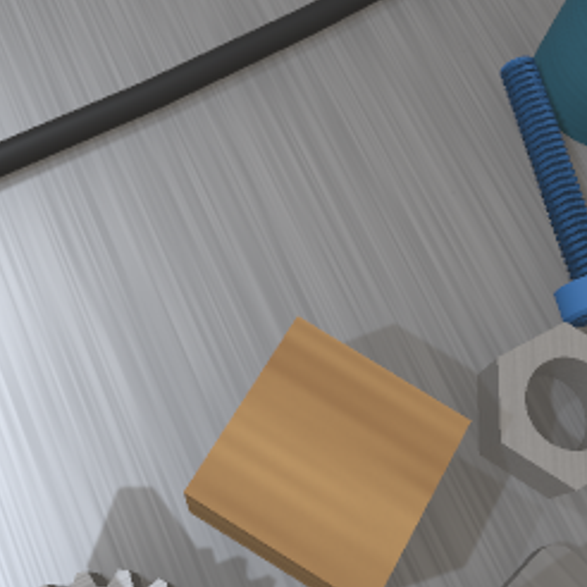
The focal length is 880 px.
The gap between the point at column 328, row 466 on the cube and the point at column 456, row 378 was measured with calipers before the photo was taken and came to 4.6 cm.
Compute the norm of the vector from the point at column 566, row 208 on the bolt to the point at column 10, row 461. 11 cm
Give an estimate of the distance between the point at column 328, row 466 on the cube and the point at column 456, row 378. 4.6 cm
